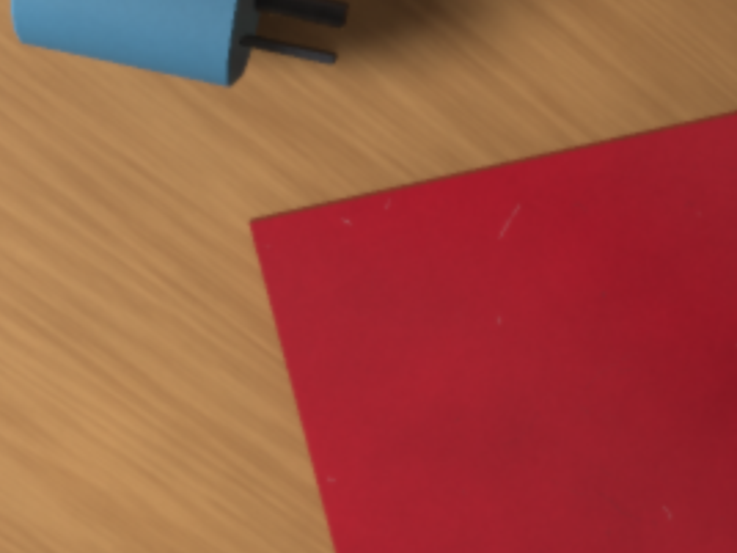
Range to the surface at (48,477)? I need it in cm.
27.1
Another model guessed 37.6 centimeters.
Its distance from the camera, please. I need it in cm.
27.1
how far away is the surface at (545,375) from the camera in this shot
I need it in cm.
25.8
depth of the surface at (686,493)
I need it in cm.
26.3
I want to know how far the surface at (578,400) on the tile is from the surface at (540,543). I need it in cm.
3.2
